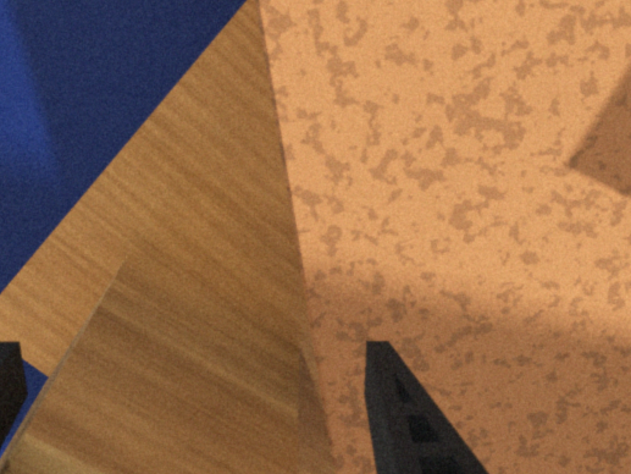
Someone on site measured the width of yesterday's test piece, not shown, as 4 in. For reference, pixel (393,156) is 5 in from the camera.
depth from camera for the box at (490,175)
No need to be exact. 5 in
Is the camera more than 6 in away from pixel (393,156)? no
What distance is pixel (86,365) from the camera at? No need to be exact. 5 in
